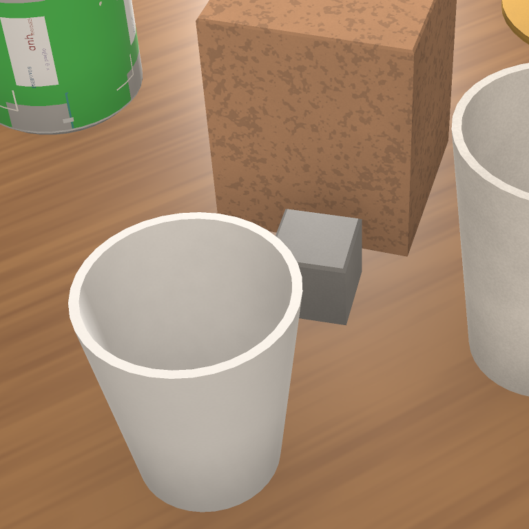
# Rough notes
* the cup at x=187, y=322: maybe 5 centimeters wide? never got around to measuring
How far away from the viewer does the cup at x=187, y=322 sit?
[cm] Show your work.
True size ≈ 6.3 cm
Edge pixels: (107, 401), (299, 312)
Apparent size = √((299 − 107)² + (401 − 312)²) = 212 px
Focal length ≈ 1220 px
Depth = focal length × true size / apparent size = 1220 × 6.3 / 212 = 36.3 cm
